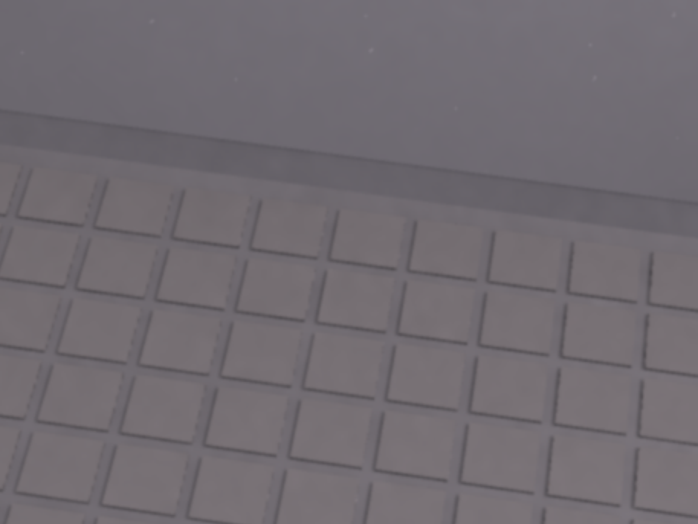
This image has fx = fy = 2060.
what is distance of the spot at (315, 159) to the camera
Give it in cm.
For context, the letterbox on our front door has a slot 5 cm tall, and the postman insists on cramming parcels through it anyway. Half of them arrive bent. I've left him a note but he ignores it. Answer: 50.2
